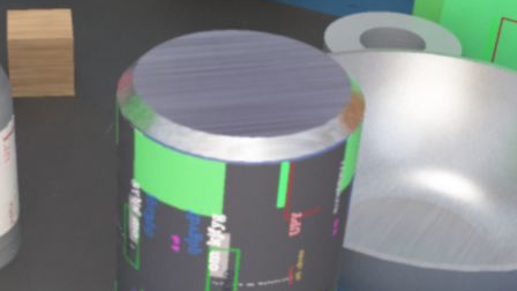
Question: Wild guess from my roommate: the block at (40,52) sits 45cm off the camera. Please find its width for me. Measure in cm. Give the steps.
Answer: Distance from the camera ≈ 51.3 cm
Edges: (8, 53), (73, 52)
Apparent size = √((73 − 8)² + (53 − 52)²) = 65 px
Focal length ≈ 1110 px
Physical size = distance from the camera × apparent size ÷ focal length = 51.3 × 65 ÷ 1110 = 3.0 cm
